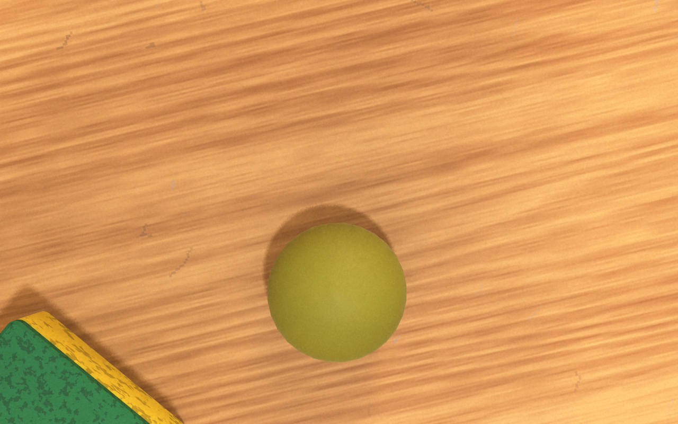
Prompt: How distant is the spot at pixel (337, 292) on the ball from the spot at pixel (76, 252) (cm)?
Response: 8.9 cm

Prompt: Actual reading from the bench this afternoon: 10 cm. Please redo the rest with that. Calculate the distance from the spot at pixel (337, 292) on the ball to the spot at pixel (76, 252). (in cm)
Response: 10 cm

